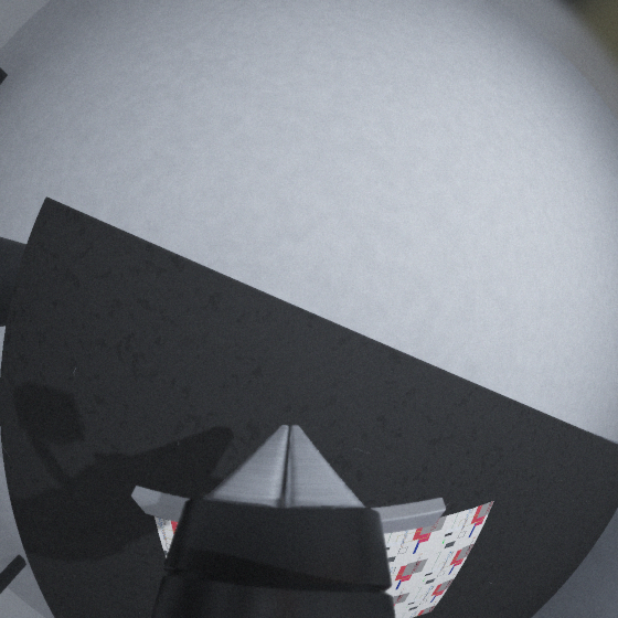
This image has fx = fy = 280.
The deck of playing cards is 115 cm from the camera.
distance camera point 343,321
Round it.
approximately 87 cm
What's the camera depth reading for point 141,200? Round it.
approximately 80 cm
